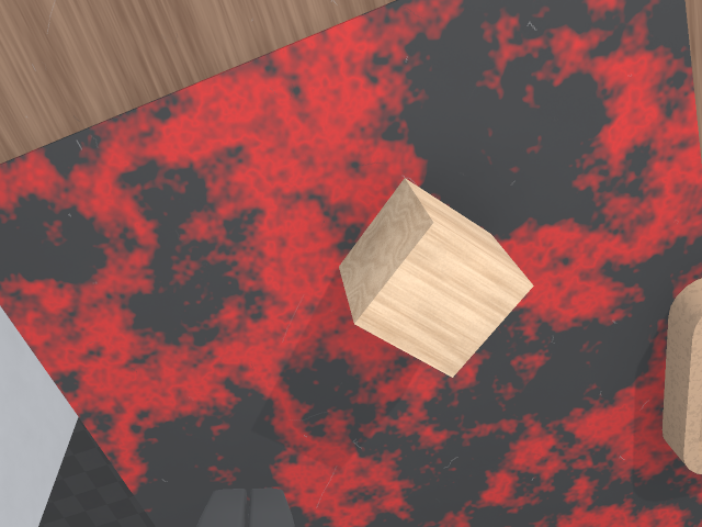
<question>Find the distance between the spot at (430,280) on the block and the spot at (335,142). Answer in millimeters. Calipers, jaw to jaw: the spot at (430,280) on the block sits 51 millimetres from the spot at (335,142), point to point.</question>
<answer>51 millimetres</answer>
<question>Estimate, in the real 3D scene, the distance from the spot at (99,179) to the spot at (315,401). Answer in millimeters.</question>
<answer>roughly 108 millimetres</answer>
